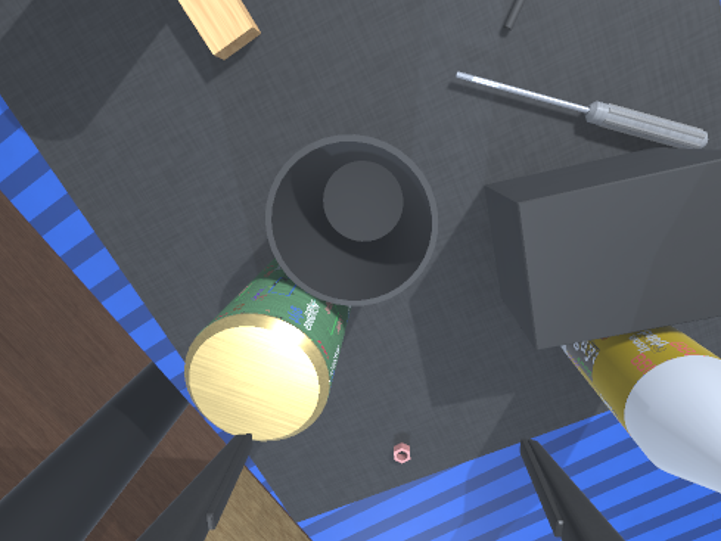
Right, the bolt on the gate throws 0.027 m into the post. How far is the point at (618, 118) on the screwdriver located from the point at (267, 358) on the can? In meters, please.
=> Close to 0.24 m.
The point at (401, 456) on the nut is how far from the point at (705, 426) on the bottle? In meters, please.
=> approx 0.22 m
